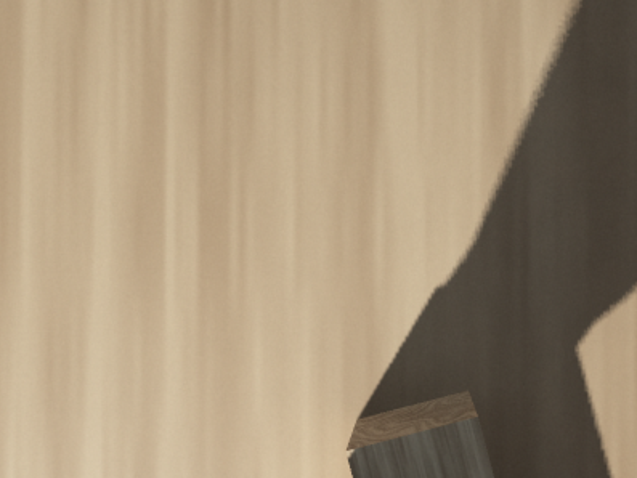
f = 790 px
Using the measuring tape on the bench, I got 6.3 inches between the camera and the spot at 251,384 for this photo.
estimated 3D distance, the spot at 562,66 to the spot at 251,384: 3.5 inches
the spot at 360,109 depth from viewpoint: 6.2 inches
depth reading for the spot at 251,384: 6.3 inches
